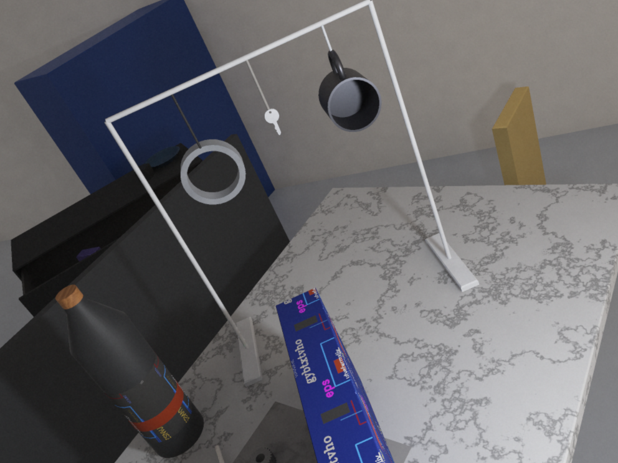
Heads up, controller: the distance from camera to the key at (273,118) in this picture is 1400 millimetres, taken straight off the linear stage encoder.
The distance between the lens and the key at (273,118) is 1400 millimetres.
